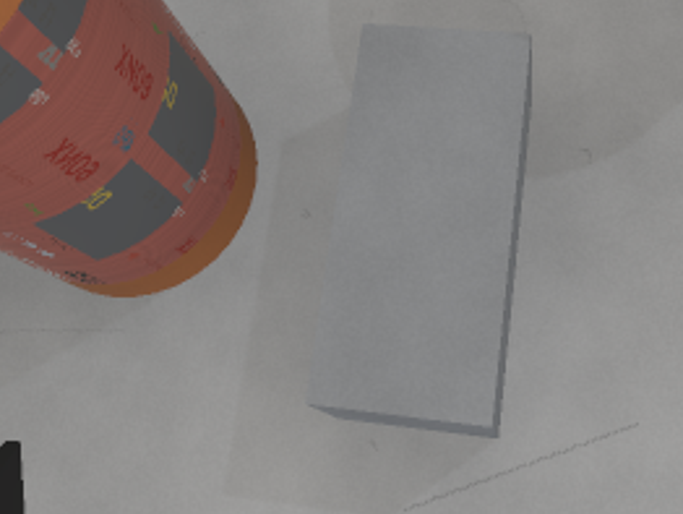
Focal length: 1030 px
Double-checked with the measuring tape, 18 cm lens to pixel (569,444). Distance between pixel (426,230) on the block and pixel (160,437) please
6.6 cm

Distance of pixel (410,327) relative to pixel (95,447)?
It comes to 7 cm.

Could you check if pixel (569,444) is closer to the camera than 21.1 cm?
yes

